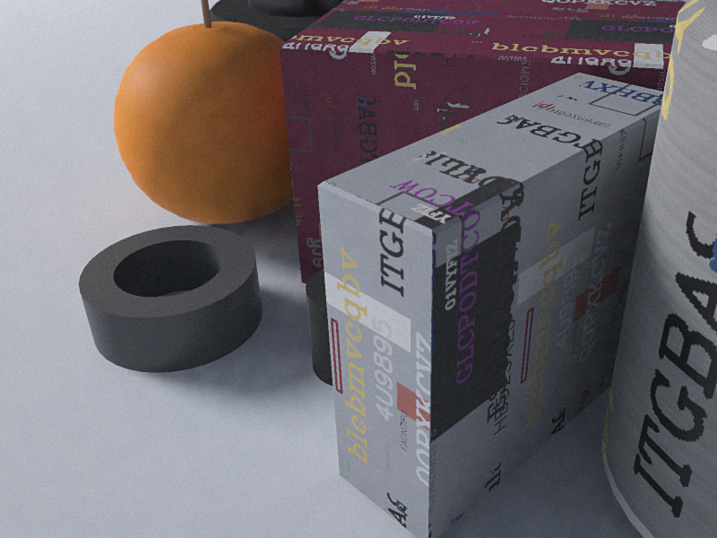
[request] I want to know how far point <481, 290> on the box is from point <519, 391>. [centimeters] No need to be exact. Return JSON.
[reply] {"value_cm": 4}
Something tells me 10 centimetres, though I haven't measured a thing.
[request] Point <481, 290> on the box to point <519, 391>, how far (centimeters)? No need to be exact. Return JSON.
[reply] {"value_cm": 4}
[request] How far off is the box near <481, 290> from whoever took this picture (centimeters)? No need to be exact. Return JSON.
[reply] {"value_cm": 14}
